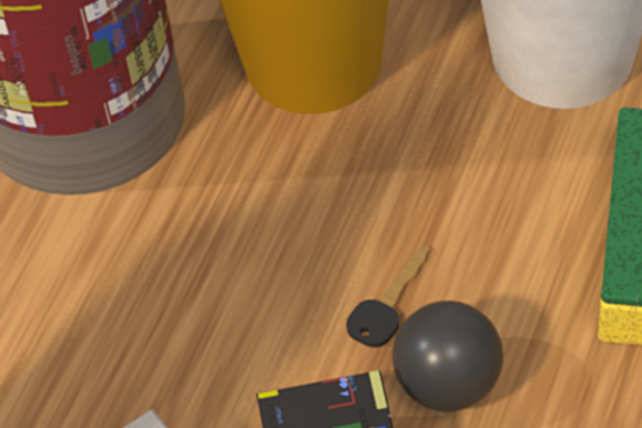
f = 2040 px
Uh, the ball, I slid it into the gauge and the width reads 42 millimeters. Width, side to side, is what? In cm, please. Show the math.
Real size = 4.2 cm (given)
There's nothing to calculate: the width is 4.2 cm.
